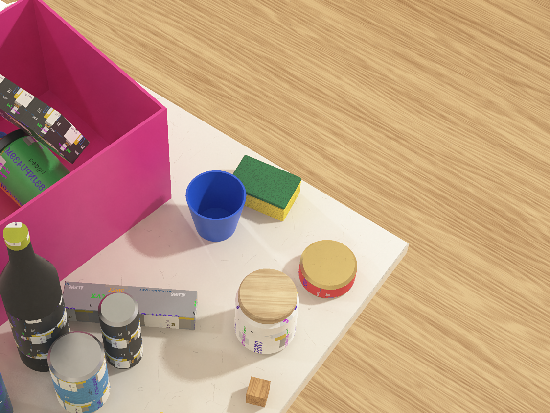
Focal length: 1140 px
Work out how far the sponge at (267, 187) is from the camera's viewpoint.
Approximately 1.73 m.

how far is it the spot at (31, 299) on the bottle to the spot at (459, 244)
Roughly 1.33 m.

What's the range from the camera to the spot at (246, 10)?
I'd say 2.92 m.

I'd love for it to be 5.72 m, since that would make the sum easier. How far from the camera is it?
Somewhere near 2.92 m.

